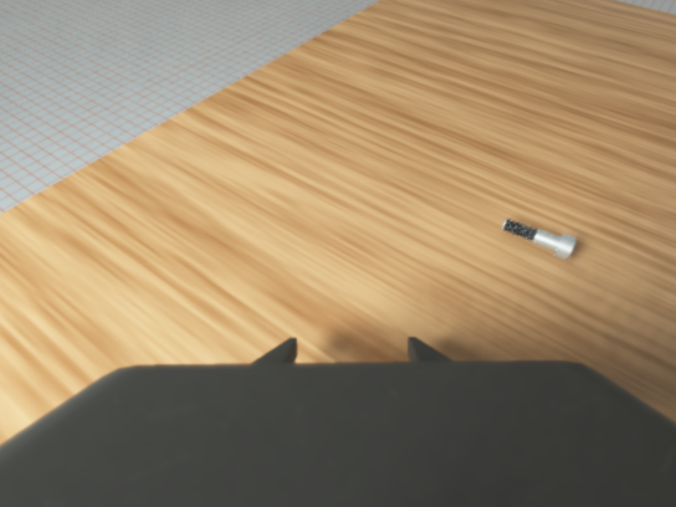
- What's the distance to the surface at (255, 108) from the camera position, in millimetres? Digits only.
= 297
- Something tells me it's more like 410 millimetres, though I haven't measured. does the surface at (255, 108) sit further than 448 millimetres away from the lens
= No.
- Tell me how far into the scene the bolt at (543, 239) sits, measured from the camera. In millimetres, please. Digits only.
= 203
